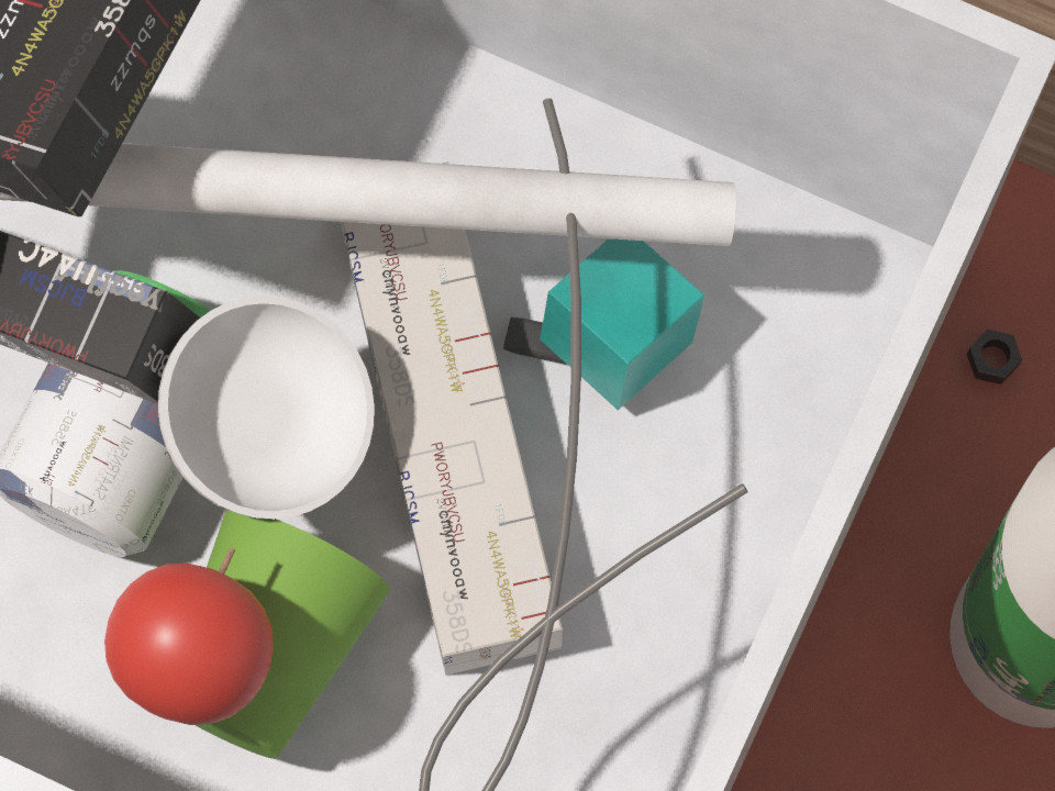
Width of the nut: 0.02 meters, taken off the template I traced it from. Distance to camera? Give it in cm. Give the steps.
Real span ~ 2.0 cm, as given
Opposite edges: (968, 350), (1019, 362)
Span in the image = sqrt((1019 - 968)**2 + (362 - 350)**2) = 52 px
Focal length ~ 3200 px
Depth = focal length * real span / span in the image = 3200 * 2.0 / 52 = 123.1 cm
